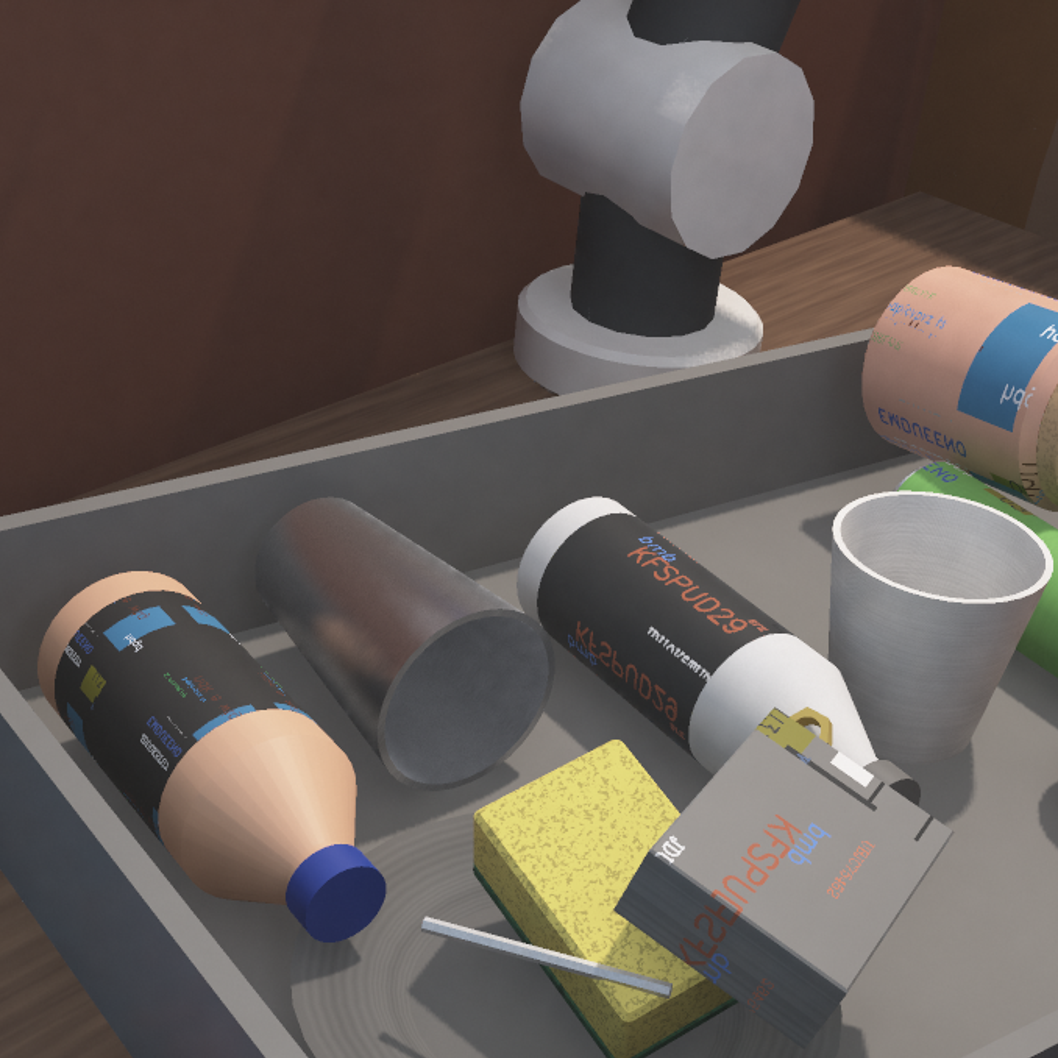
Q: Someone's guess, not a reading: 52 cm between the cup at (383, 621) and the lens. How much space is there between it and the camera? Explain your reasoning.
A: Real size ≈ 6.8 cm
Edge pixels: (347, 714), (445, 561)
Apparent size = √((445 − 347)² + (714 − 561)²) = 182 px
Focal length ≈ 1930 px
Depth = focal length × real size / apparent size = 1930 × 6.8 / 182 = 72.1 cm
